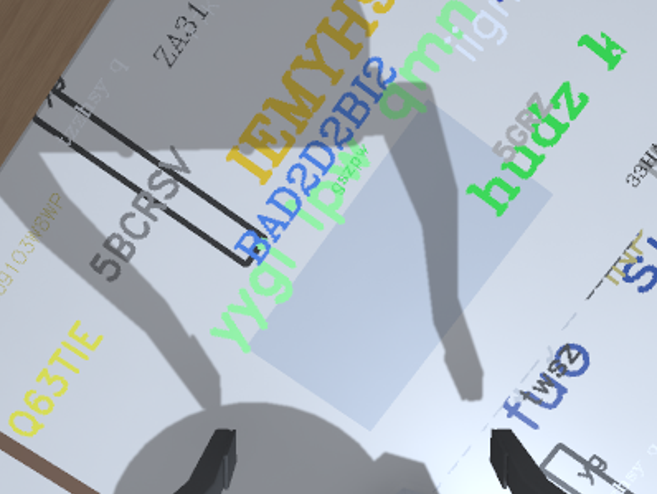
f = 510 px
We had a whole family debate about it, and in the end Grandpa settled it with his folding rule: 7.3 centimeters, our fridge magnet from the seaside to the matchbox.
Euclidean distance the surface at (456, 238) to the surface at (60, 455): 15.9 centimeters.
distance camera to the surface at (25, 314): 17.8 centimeters.
